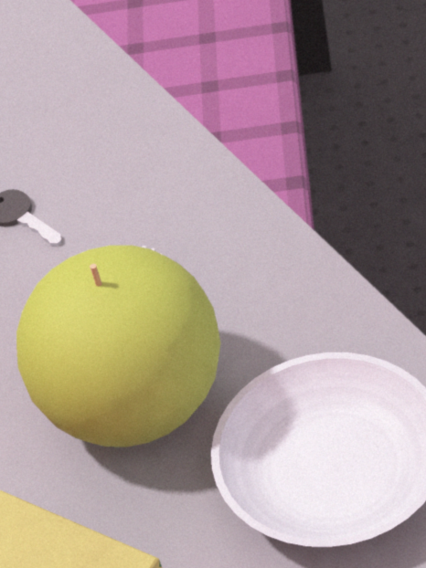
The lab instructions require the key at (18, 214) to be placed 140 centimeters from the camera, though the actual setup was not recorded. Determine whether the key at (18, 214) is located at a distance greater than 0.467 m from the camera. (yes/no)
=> yes
